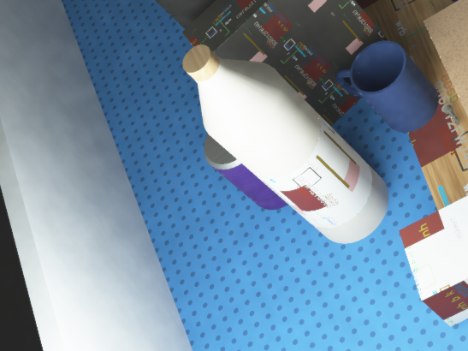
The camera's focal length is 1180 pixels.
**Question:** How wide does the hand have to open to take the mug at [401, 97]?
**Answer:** 6.5 cm wide.

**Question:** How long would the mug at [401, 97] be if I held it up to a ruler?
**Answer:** It comes to about 10.6 cm.

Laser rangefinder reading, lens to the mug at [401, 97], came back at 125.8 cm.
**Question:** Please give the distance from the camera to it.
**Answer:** That's 125.8 cm.

